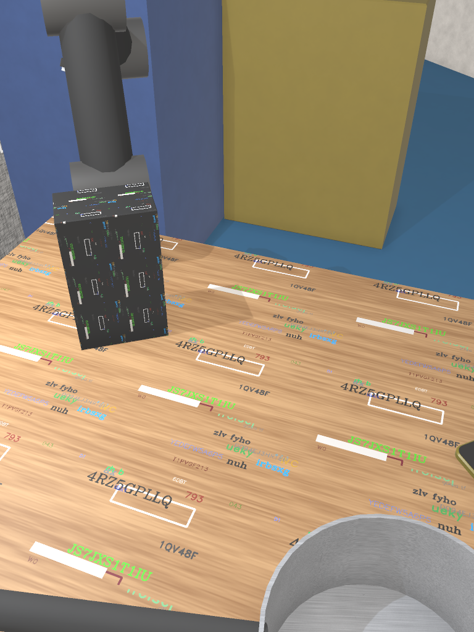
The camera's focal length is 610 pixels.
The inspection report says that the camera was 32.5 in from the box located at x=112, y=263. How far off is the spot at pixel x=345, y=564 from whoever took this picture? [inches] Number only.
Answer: 23.6
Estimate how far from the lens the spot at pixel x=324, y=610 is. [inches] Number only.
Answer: 23.8
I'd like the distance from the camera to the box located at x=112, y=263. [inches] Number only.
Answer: 32.5
